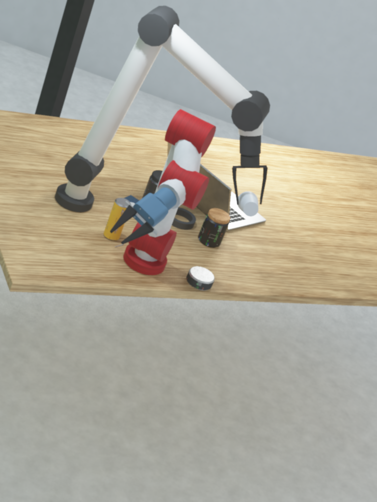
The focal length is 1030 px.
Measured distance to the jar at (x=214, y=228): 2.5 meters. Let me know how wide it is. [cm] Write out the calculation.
Distance from the camera ≈ 250.0 cm (your figure)
Opposite edges: (202, 223), (225, 232)
Span in the image = √((225 - 202)² + (232 - 223)²) = 25 px
Physical span = distance from the camera · span in the image / focal length = 250.0 · 25 / 1030 = 6.1 cm
